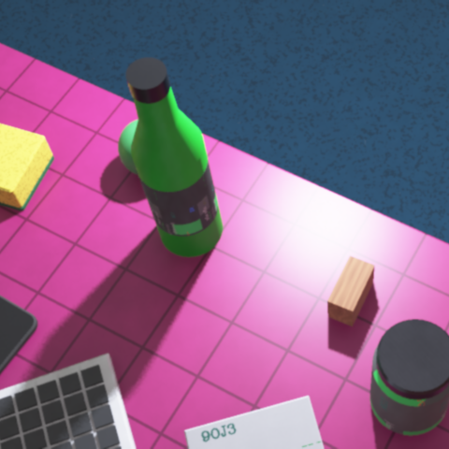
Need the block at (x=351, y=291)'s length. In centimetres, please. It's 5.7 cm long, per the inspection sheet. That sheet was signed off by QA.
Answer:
5.7 cm
